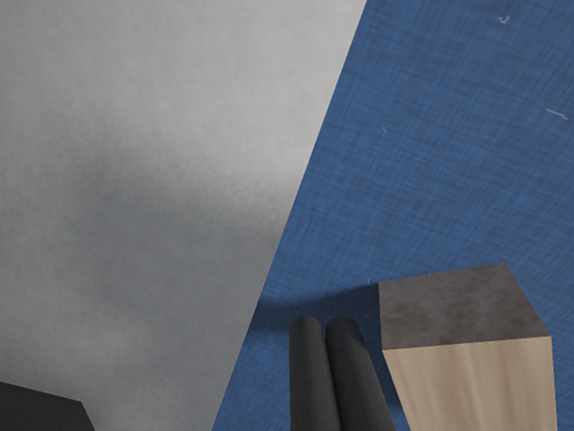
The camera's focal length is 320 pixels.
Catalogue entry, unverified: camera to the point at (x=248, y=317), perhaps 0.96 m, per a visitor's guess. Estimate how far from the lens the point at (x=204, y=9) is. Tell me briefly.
The depth is 0.708 m.

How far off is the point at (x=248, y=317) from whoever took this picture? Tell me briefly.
Roughly 1.145 m from the viewpoint.

